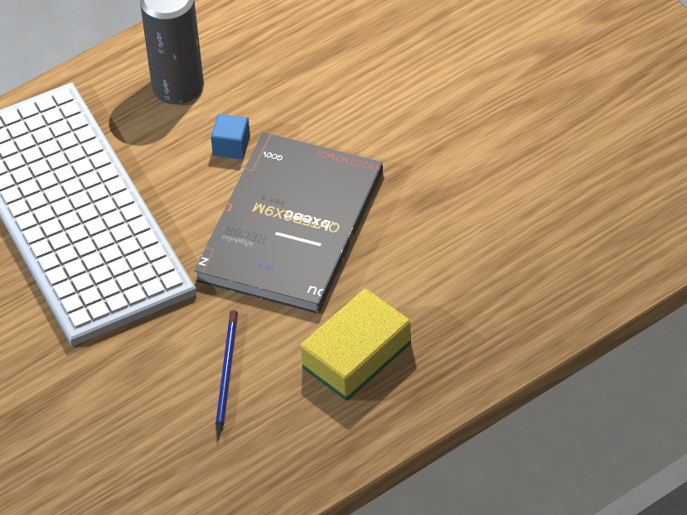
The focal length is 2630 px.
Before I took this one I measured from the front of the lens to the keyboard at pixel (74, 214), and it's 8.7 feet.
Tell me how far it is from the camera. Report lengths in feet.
8.7 feet
